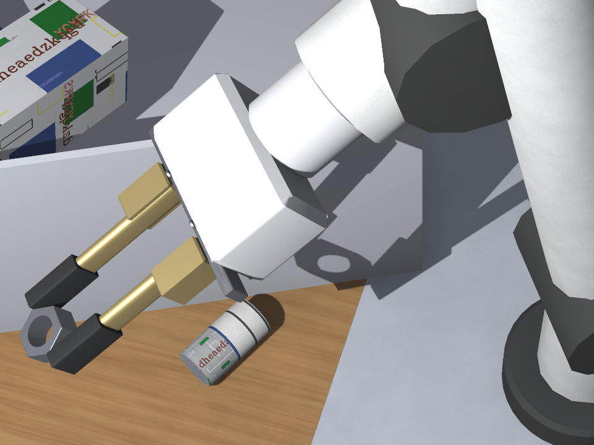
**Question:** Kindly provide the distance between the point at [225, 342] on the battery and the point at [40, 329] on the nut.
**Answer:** My estimate is 29.6 cm.

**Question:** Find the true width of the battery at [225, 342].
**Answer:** 3.2 cm, roughly.

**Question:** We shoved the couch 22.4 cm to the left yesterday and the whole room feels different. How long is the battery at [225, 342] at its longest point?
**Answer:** Estimated 6.5 cm.

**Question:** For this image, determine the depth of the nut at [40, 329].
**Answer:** About 76.2 cm.

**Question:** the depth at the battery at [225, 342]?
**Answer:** Its depth is about 105 cm.

